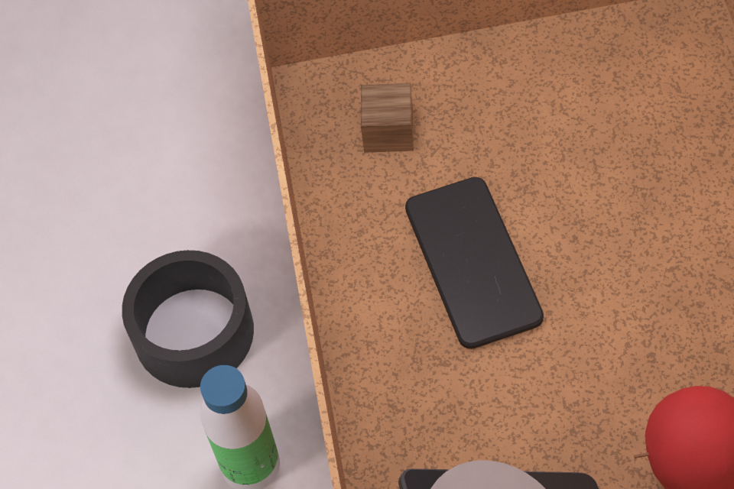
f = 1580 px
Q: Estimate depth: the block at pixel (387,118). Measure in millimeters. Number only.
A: 1267
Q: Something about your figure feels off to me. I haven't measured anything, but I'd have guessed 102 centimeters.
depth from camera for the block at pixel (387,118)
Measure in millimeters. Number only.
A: 1267
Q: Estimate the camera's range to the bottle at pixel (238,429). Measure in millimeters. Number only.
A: 1073
